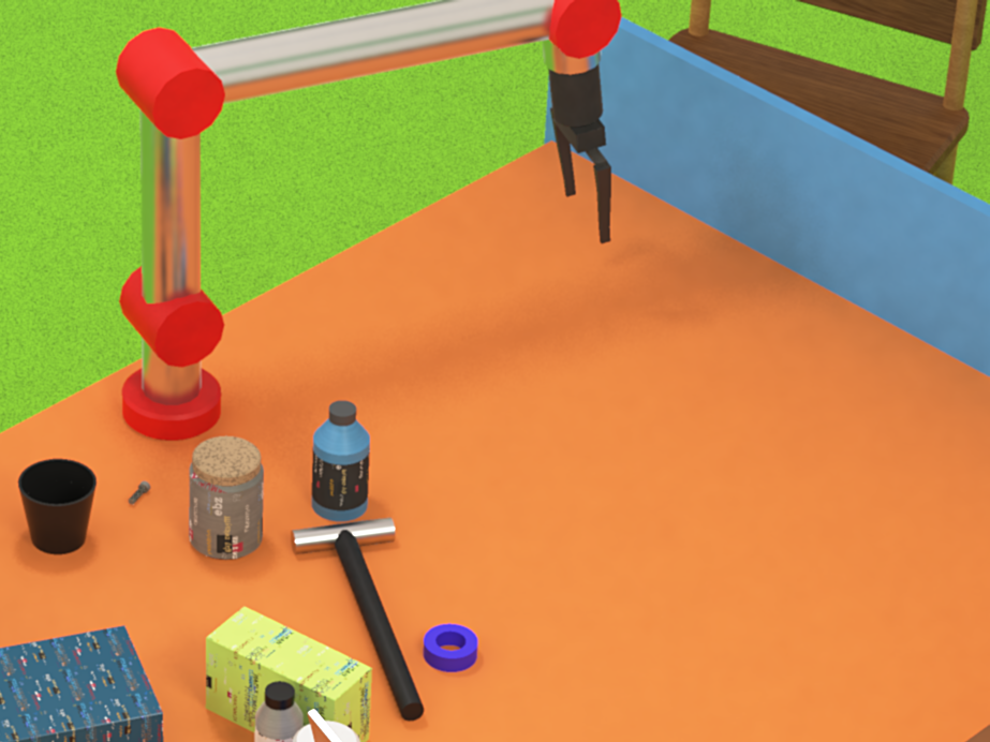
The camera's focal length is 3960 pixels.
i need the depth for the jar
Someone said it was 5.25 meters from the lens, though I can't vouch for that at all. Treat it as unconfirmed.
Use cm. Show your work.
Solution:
Physical size ≈ 7.9 cm
Endpoints: (189, 498), (263, 498)
Size in the image = 263 − 189 = 74 px
Distance = focal length × physical size ÷ size in the image = 3960 × 7.9 ÷ 74 = 422.8 cm
